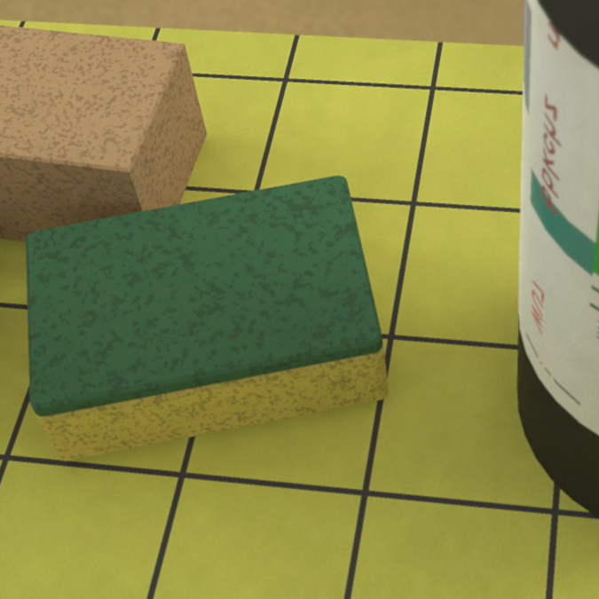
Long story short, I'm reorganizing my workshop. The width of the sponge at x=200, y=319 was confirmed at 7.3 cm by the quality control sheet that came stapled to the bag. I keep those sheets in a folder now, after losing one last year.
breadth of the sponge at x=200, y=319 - 7.3 cm.
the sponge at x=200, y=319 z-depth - 40 cm.
